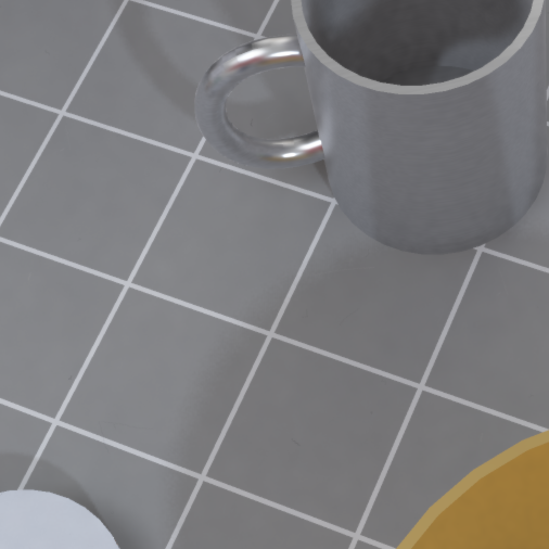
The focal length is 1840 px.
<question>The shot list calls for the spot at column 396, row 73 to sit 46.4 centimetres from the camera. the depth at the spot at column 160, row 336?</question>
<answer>60.5 centimetres</answer>
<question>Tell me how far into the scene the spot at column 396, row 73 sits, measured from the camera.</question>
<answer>63.4 centimetres</answer>
